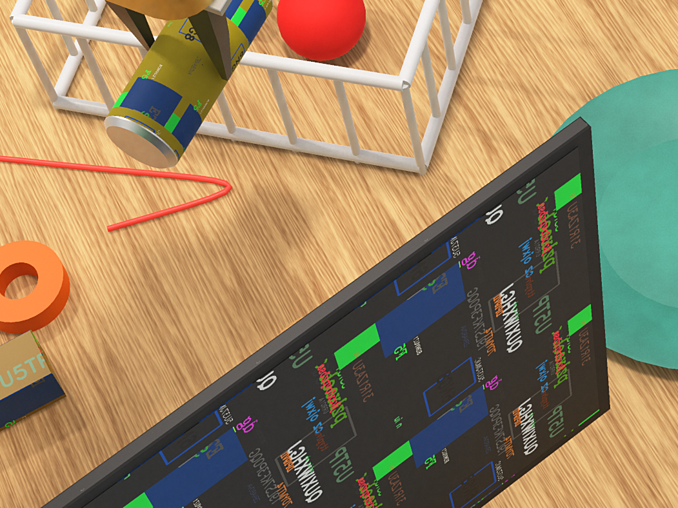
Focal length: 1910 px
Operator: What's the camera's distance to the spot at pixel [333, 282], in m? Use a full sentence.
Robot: The spot at pixel [333, 282] is at a depth of 1.418 m.
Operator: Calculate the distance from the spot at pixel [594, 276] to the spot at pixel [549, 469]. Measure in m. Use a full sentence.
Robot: The 3D distance between the spot at pixel [594, 276] and the spot at pixel [549, 469] comes to 0.306 m.
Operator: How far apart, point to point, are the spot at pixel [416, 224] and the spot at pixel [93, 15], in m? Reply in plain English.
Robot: Straight-line distance, the spot at pixel [416, 224] to the spot at pixel [93, 15]: 0.338 m.
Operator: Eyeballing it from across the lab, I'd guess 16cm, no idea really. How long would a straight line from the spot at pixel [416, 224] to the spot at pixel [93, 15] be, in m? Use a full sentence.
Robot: As the crow flies, the spot at pixel [416, 224] to the spot at pixel [93, 15] is 0.338 m.
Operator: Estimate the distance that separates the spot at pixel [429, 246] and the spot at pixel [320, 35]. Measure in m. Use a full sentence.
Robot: A string stretched from the spot at pixel [429, 246] to the spot at pixel [320, 35] would measure 0.596 m.
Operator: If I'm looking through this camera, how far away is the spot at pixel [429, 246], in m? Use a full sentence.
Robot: The distance from the camera to the spot at pixel [429, 246] is 0.905 m.
